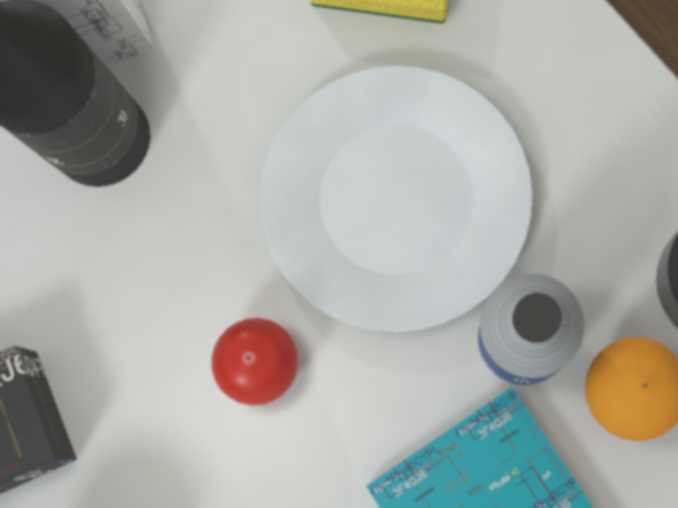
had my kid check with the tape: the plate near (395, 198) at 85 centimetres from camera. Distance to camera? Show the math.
Distance from the camera = 85.0 cm (your figure)
No estimate is needed, so the answer is 85.0 cm.
